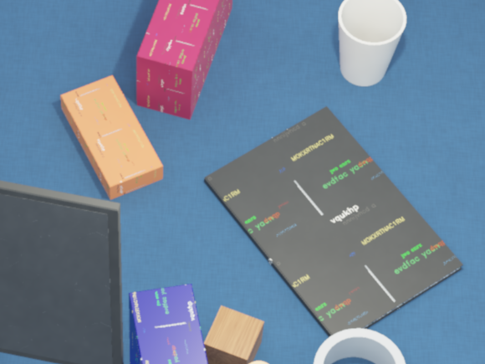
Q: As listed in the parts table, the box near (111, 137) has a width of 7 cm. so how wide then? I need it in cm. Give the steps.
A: Real size = 7.0 cm, as given
There's nothing to calculate: the width is 7.0 cm.
